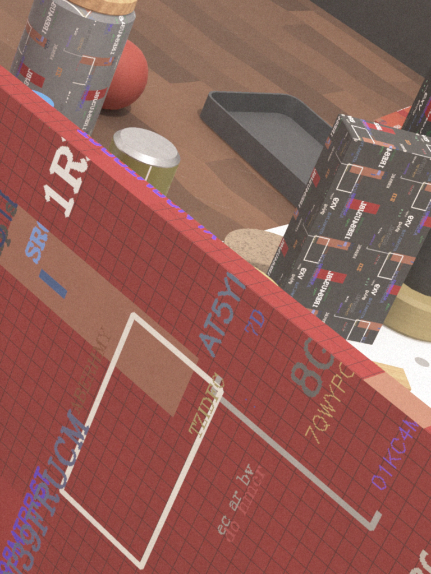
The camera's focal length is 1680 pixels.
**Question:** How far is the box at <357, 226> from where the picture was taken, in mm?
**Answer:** 1332

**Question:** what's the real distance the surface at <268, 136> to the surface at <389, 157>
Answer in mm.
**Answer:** 399

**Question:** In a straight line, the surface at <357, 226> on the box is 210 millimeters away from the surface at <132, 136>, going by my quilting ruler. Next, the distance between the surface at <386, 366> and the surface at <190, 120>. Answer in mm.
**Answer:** 458

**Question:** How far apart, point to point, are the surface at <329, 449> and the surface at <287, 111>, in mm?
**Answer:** 981

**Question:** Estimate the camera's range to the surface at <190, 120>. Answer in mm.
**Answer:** 1723

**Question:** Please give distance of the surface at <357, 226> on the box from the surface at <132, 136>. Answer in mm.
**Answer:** 210

